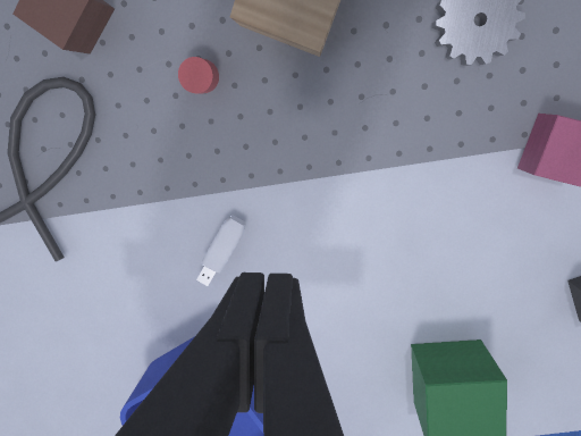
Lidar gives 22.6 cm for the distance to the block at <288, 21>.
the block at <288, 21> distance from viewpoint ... 22.6 cm
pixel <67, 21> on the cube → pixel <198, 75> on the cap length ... 7 cm
